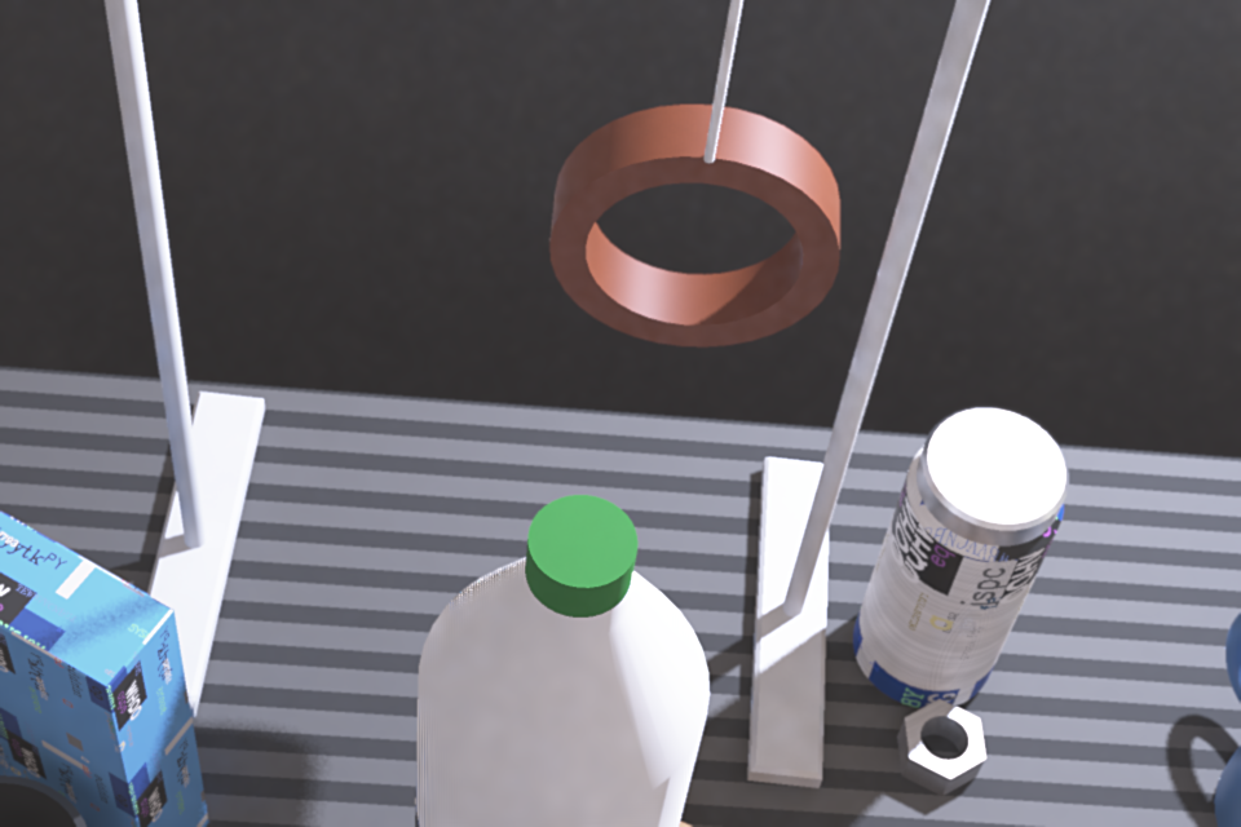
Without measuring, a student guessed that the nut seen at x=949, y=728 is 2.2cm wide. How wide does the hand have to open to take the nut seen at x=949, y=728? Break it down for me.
Depth ≈ 87.8 cm
Opposite edges: (901, 728), (980, 767)
Span in pixels = √((980 − 901)² + (767 − 728)²) = 88 px
Focal length ≈ 2110 px
Real span = depth × span in pixels / focal length = 87.8 × 88 / 2110 = 3.7 cm
